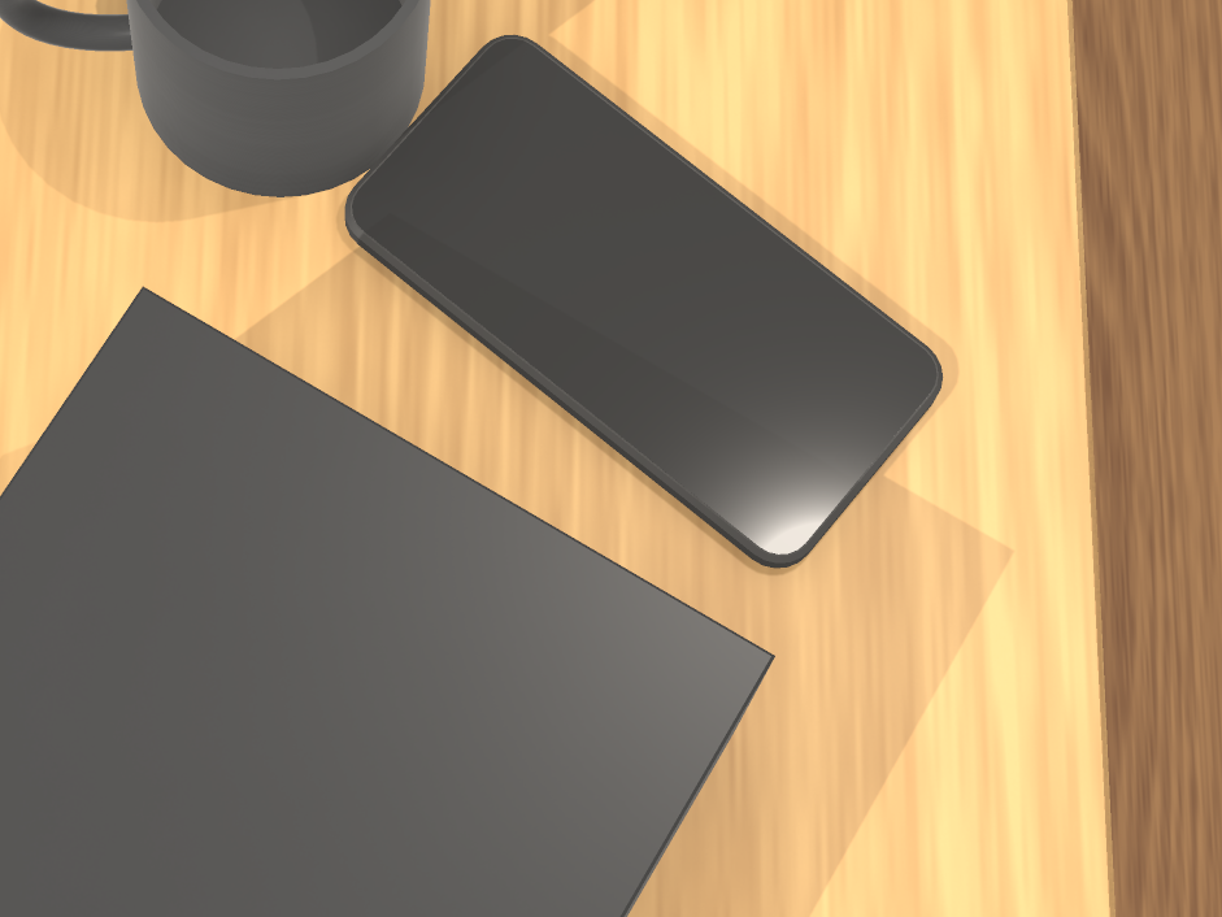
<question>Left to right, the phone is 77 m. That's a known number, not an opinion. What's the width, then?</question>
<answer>Roughly 77 mm. The 77 m figure must have the wrong number or unit.</answer>
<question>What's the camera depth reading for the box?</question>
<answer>783 mm</answer>
